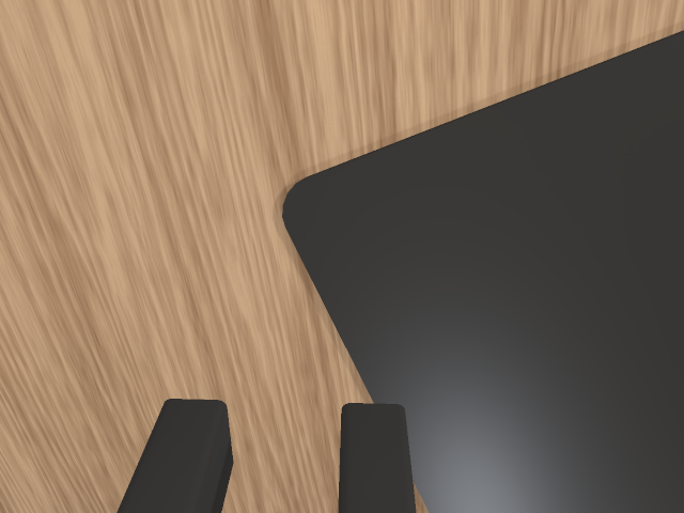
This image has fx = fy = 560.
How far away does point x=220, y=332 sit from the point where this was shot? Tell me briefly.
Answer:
In camera coordinates, point x=220, y=332 has a depth of 16.2 cm.
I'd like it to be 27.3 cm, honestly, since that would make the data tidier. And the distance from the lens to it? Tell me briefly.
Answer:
The depth of point x=220, y=332 is 16.2 cm.
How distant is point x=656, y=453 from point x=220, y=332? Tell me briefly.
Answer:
The straight-line distance between point x=220, y=332 and point x=656, y=453 is 14.7 cm.
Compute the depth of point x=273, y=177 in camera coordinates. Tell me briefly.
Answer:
The range from the camera to point x=273, y=177 is 13.9 cm.
